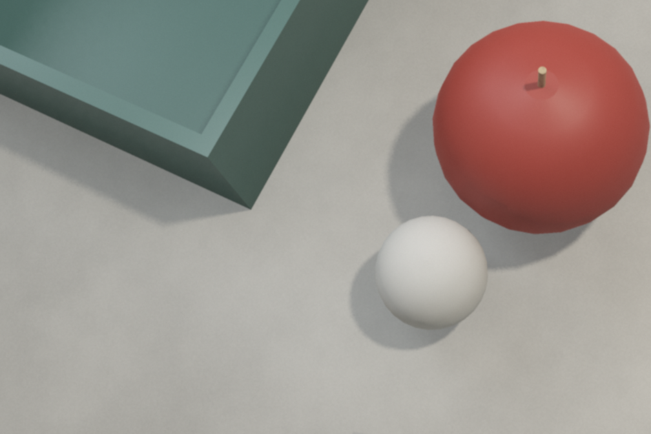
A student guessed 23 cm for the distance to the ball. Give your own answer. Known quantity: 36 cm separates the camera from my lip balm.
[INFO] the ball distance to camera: 31.1 cm
